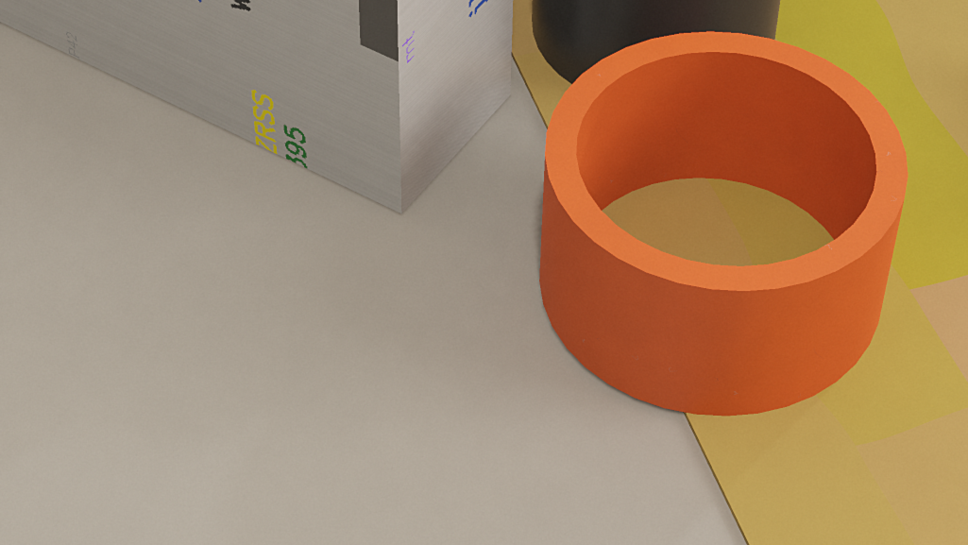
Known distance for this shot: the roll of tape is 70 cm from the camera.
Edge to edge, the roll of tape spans 10 cm.
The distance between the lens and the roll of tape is 70 cm.
